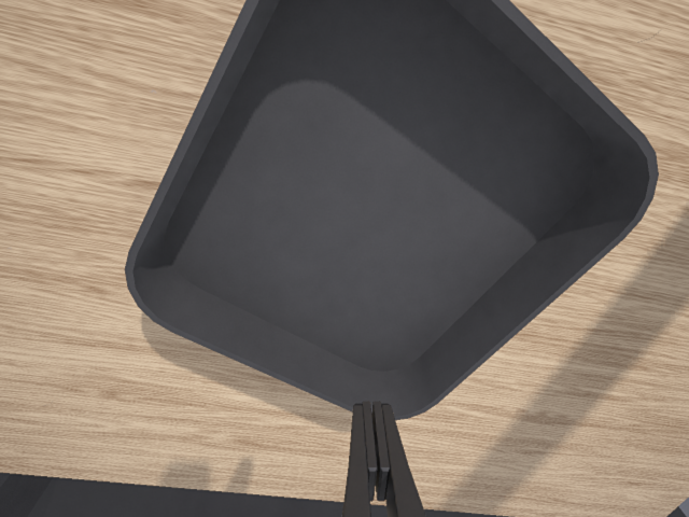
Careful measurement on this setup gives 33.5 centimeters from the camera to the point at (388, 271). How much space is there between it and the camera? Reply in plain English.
Depth: 33.5 centimeters.
